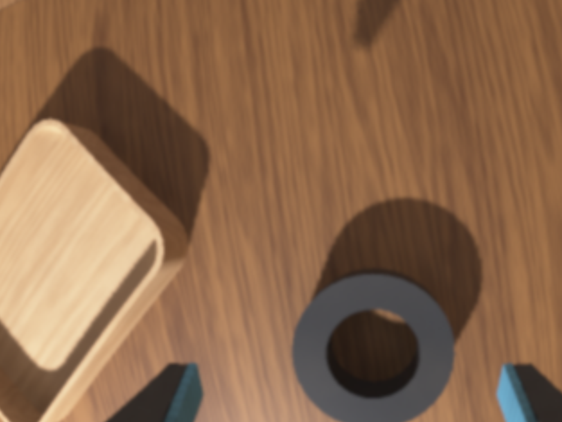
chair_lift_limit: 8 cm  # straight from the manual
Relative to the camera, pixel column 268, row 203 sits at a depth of 19.1 cm.
